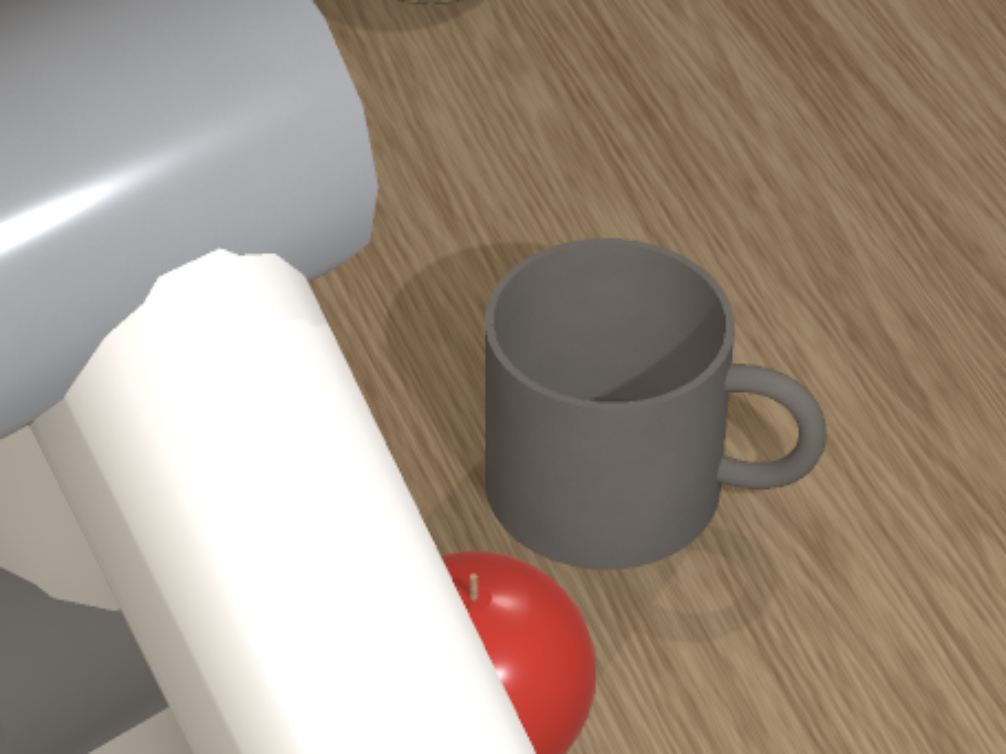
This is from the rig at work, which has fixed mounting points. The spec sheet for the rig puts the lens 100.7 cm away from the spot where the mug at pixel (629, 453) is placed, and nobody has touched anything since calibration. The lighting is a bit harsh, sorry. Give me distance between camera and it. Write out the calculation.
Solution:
Depth: about 100.7 cm (as stated)
Answer: 100.7 cm
